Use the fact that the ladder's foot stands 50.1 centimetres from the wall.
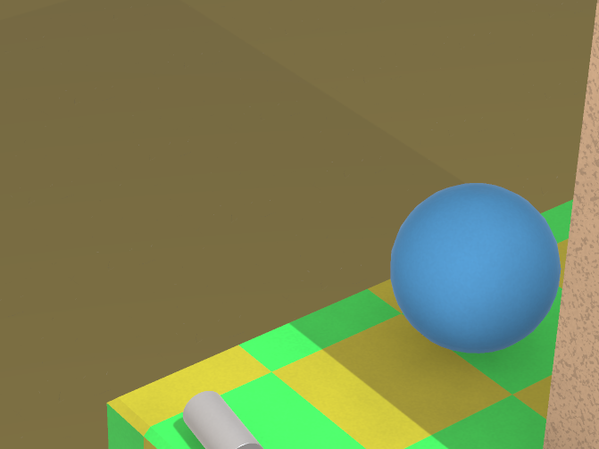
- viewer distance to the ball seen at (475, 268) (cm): 45.9
